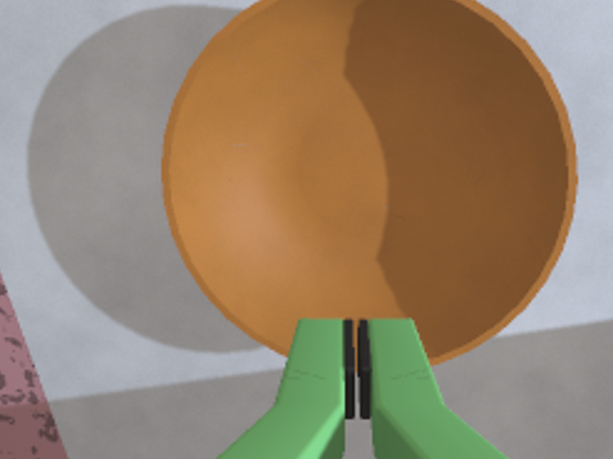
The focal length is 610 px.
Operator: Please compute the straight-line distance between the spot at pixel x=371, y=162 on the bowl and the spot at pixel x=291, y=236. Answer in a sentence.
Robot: It comes to 45mm.
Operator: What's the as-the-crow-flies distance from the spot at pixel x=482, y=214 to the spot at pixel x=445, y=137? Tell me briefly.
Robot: Estimated: 34mm.
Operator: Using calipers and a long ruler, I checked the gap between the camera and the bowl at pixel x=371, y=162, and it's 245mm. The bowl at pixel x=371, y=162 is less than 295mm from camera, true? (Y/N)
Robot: Y
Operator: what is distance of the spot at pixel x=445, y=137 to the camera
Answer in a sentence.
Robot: That's 237mm.
